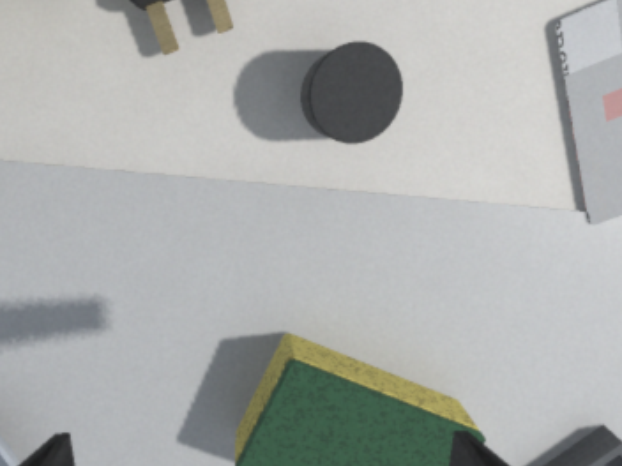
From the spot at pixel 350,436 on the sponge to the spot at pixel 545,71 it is 17 cm.
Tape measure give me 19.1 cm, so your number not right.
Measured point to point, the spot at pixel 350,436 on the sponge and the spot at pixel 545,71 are 19.1 cm apart.
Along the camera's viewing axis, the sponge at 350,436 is 25.9 cm out.
